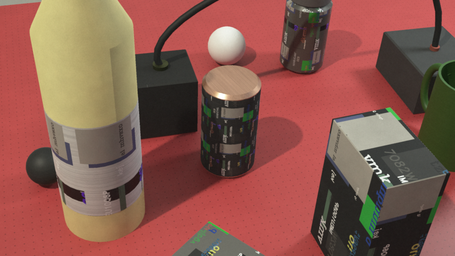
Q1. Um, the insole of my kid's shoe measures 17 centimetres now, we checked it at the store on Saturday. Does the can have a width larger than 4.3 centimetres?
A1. yep

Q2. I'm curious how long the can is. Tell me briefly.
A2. Roughly 13.3 centimetres.

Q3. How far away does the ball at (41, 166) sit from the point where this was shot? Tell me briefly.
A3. About 66.7 centimetres.

